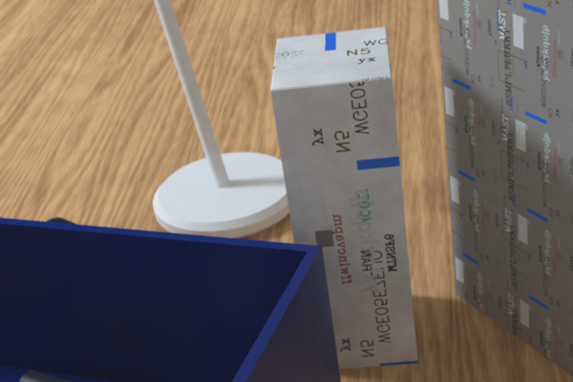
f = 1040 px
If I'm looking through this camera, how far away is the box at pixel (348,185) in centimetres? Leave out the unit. 58.4
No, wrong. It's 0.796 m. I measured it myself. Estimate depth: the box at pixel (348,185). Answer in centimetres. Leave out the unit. 79.6
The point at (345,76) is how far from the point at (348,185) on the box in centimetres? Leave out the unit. 8.8
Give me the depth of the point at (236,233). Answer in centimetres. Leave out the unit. 108
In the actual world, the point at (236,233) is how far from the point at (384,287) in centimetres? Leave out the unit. 27.3
